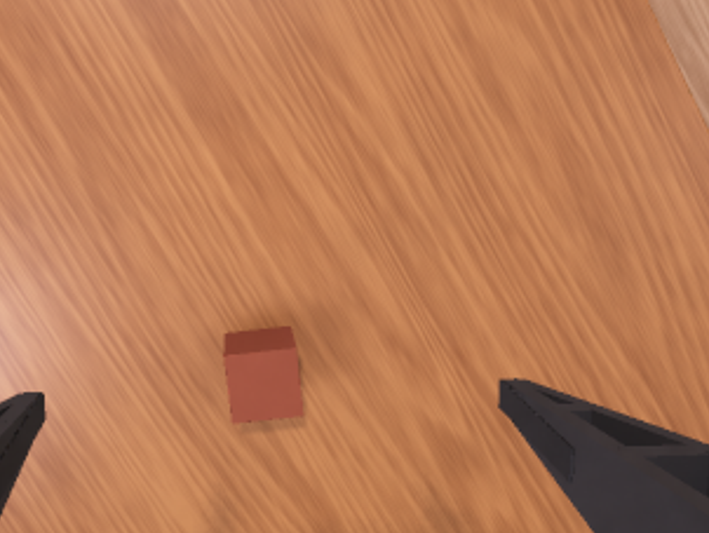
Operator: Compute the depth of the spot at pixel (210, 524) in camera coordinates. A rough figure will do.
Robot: 0.45 metres
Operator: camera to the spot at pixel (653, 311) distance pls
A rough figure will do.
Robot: 0.47 metres
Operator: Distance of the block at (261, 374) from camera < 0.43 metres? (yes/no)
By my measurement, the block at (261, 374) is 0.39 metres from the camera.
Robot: yes
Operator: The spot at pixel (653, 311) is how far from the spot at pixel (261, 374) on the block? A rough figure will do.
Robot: 0.24 metres
